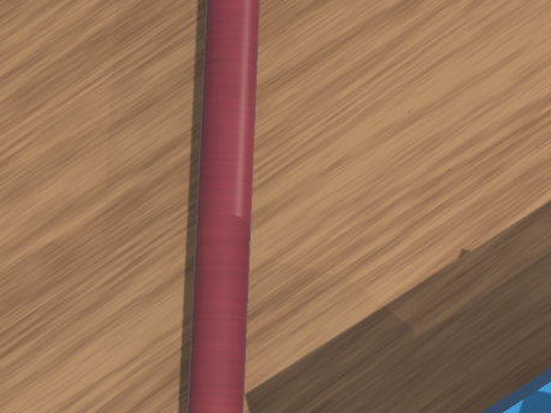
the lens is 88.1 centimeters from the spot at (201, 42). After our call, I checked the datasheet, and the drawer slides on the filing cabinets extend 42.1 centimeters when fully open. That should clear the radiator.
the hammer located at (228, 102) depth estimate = 84.7 centimeters
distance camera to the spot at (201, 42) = 88.1 centimeters
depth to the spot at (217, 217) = 83.7 centimeters
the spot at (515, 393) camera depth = 84.2 centimeters
